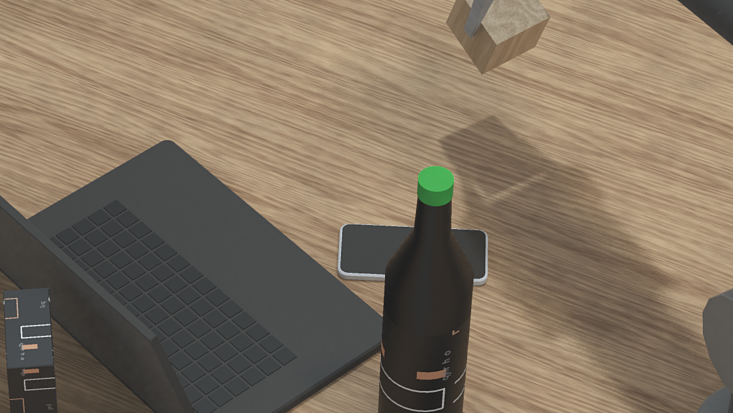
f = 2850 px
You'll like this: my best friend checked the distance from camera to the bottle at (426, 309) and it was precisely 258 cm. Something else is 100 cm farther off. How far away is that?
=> 358 cm
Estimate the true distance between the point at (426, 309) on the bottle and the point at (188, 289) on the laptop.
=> Around 35 cm
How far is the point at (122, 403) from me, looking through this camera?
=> Around 275 cm
